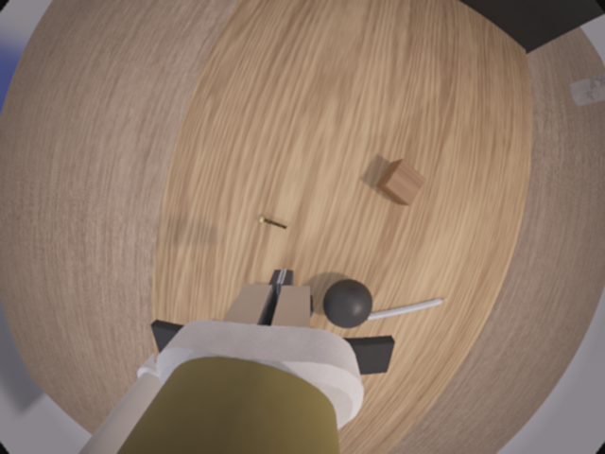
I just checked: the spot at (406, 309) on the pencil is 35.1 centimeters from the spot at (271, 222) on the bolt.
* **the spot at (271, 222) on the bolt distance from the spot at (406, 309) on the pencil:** 35.1 centimeters
